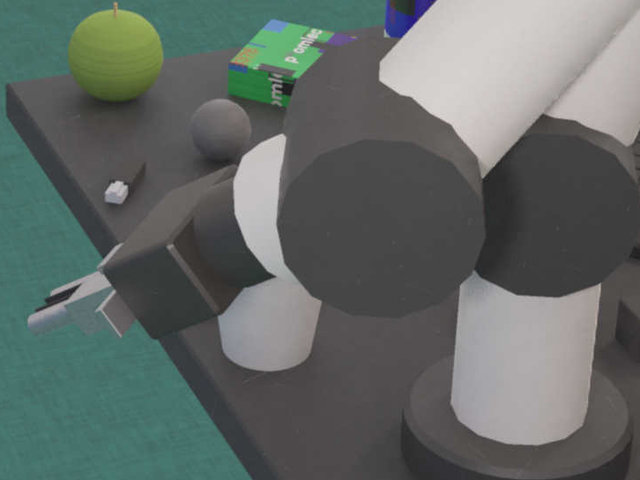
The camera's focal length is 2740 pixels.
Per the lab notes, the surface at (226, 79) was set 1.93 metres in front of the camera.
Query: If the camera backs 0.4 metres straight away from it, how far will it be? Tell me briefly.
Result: It works out to 2.33 metres.
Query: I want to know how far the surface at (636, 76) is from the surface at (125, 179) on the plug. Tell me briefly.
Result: I get 0.49 metres.
